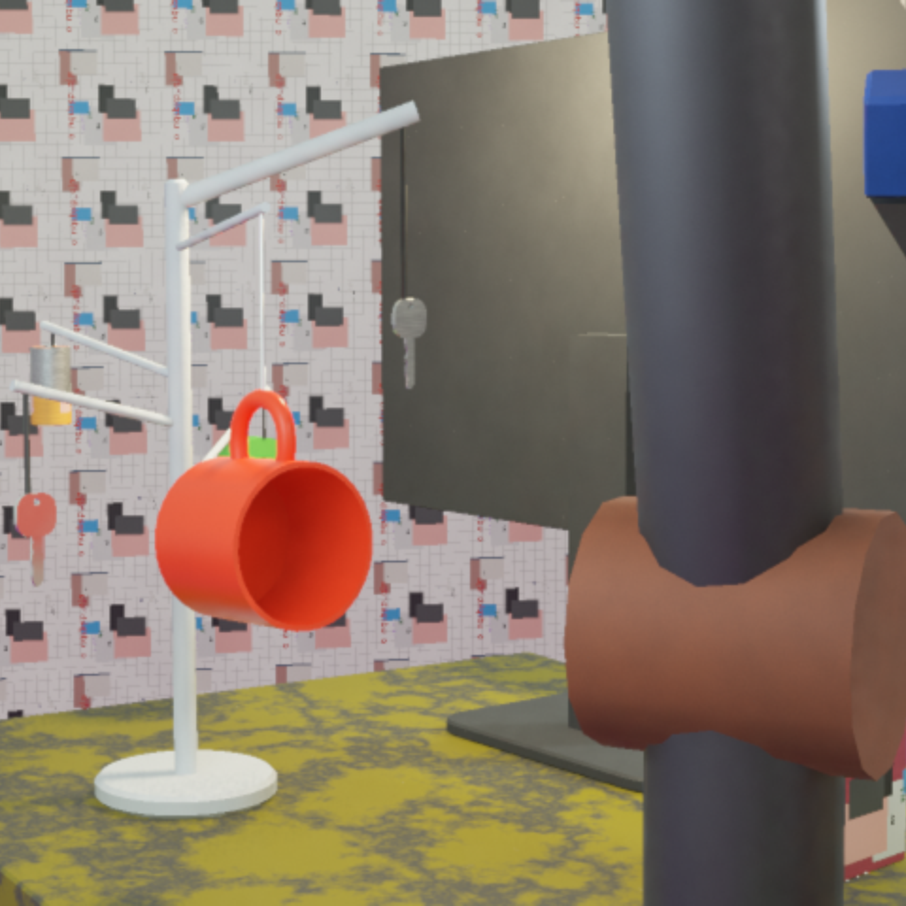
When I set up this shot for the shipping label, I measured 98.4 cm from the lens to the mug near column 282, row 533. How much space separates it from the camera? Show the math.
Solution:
Distance from the camera ≈ 98.4 cm (your figure)
Answer: 98.4 cm
